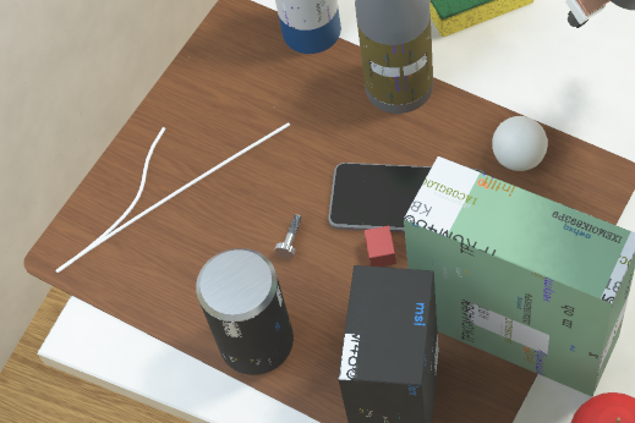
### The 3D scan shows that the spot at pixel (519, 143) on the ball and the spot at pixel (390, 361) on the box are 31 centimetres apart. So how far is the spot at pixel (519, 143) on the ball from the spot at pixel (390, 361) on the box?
Using the given value, 31 centimetres.

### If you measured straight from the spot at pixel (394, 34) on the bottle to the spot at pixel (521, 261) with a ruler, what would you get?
28.7 centimetres

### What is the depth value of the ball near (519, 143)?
The depth is 123.3 centimetres.

